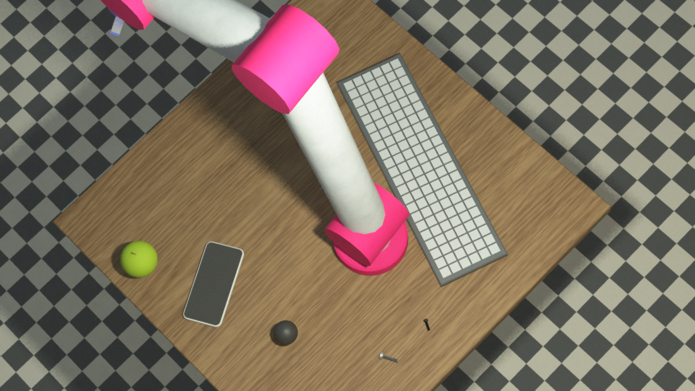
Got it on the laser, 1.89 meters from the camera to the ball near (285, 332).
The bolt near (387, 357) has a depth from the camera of 1.89 meters.
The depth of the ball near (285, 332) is 1.89 meters.
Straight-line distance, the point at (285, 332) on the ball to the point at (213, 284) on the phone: 0.13 meters.
